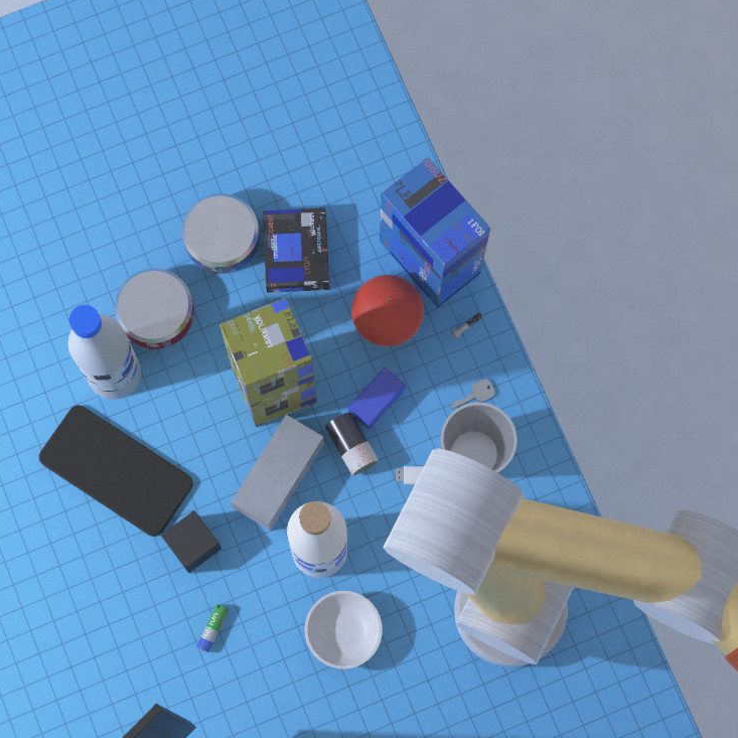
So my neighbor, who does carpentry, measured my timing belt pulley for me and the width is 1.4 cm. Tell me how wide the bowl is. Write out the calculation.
Depth ~ 197.7 cm
Edge pixels: (305, 629), (382, 629)
Size in the image = 382 - 305 = 77 px
Focal length ~ 1870 px
Actual size = depth * size in the image / focal length = 197.7 * 77 / 1870 = 8.1 cm
